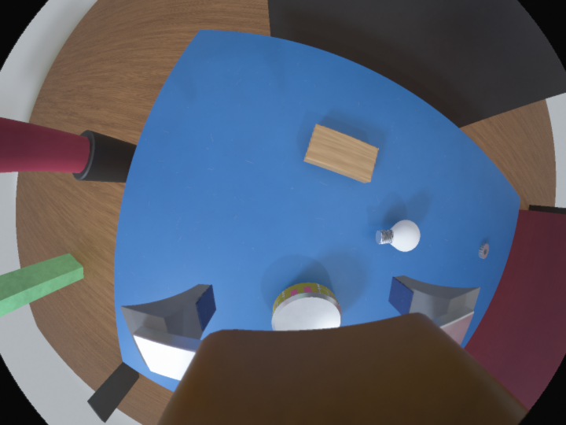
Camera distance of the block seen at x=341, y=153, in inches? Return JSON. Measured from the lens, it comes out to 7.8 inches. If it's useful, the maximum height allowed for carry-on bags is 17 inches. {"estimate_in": 7.8}
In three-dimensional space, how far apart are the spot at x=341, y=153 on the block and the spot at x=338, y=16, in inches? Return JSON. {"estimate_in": 19}
